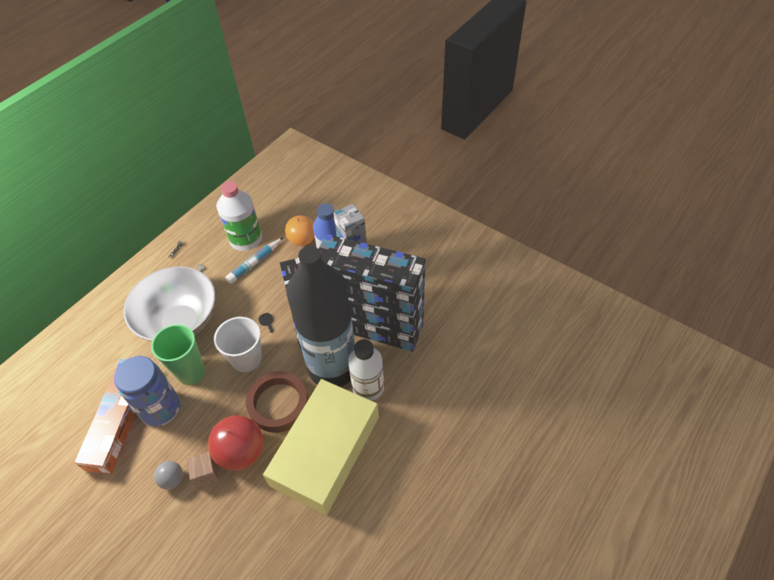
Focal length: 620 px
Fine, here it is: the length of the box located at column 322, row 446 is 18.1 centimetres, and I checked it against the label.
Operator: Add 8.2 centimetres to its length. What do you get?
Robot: 26.3 centimetres
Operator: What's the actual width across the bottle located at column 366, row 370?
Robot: 5.1 centimetres
